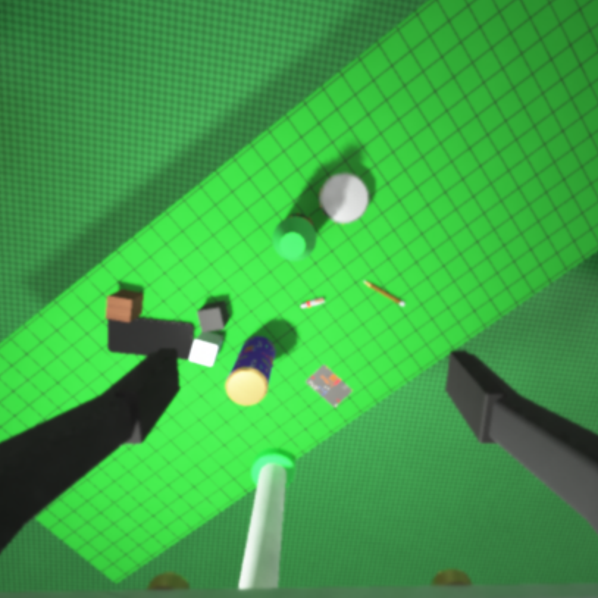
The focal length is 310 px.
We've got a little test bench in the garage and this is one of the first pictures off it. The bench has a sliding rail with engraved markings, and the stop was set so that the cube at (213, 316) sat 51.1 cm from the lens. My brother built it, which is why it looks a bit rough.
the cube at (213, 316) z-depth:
51.1 cm.
